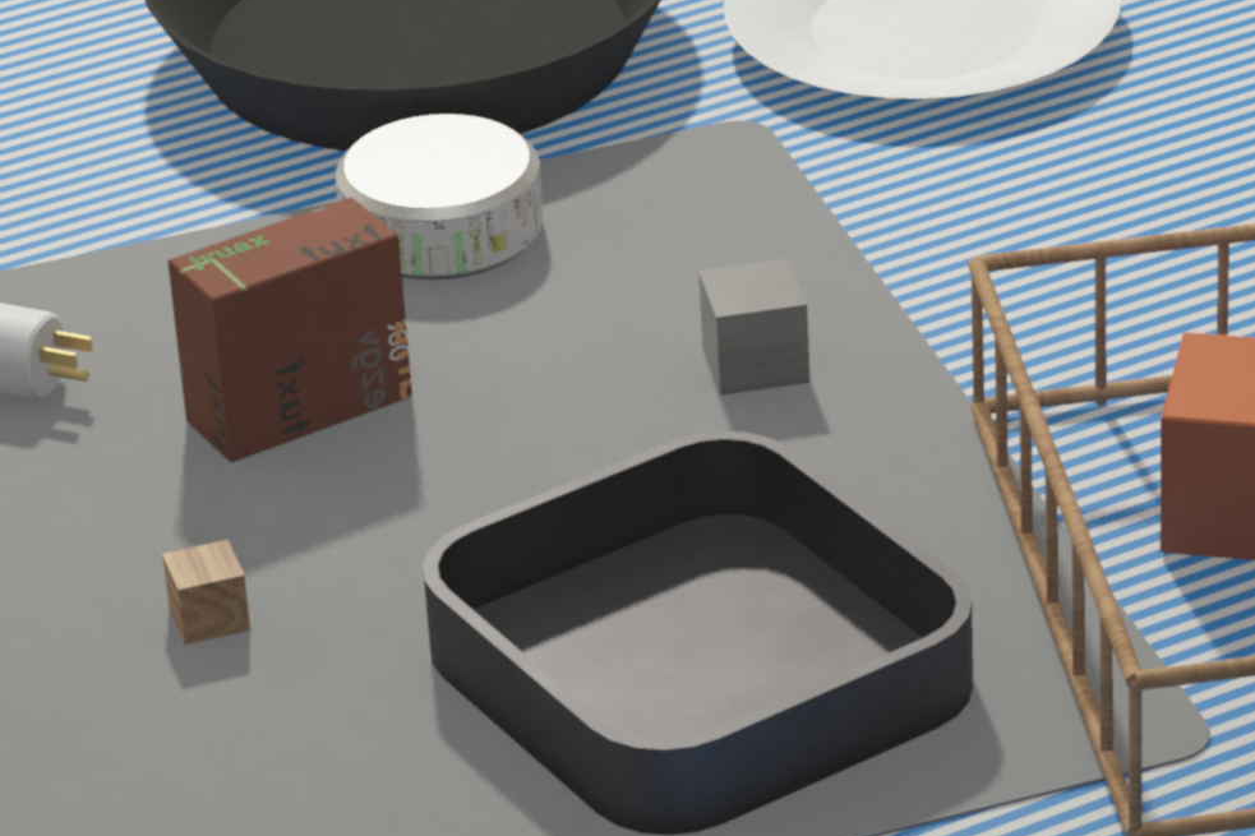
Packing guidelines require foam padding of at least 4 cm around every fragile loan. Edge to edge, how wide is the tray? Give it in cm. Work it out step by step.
Depth ~ 192.1 cm
Edges: (488, 716), (916, 543)
Size in pixels = sqrt((916 - 488)**2 + (716 - 543)**2) = 462 px
Focal length ~ 5250 px
Real size = depth * size in pixels / focal length = 192.1 * 462 / 5250 = 16.9 cm
